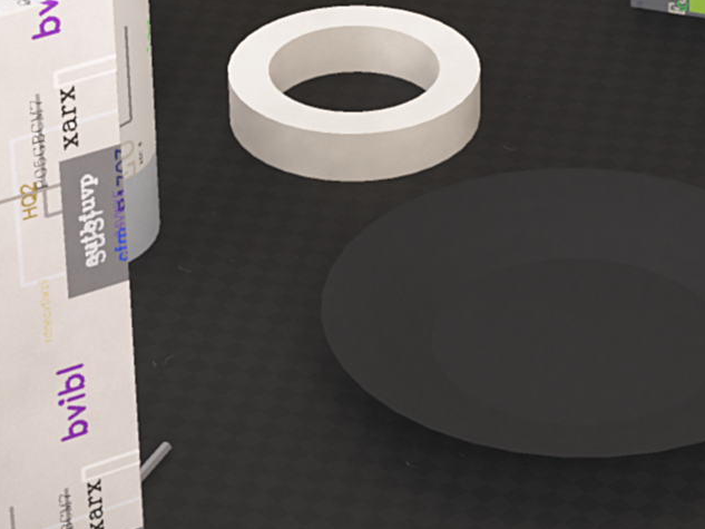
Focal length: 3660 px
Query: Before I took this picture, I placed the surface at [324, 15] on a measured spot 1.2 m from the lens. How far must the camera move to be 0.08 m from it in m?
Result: 1.12 m
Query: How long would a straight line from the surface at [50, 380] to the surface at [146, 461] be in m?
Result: 0.14 m
